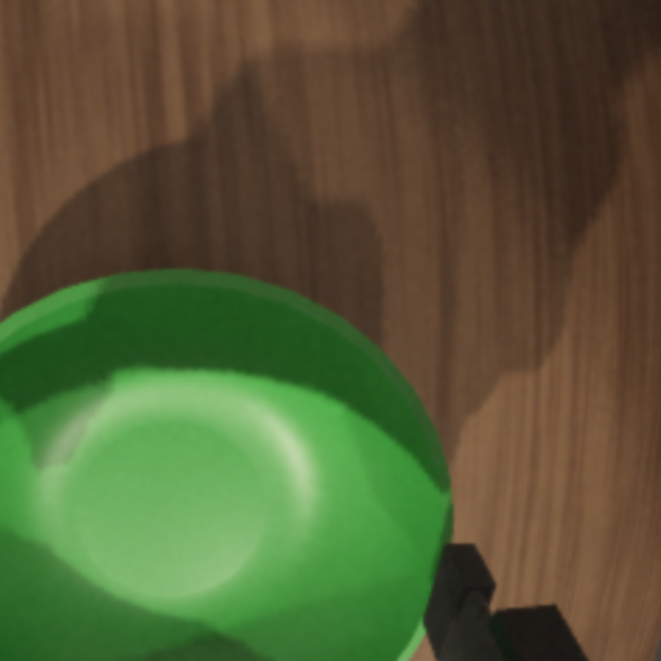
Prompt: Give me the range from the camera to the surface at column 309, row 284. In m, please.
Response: 0.172

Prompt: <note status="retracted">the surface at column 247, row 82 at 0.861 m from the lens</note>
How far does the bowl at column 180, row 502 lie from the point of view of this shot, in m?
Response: 0.164

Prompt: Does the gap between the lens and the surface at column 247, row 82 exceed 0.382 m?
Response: no

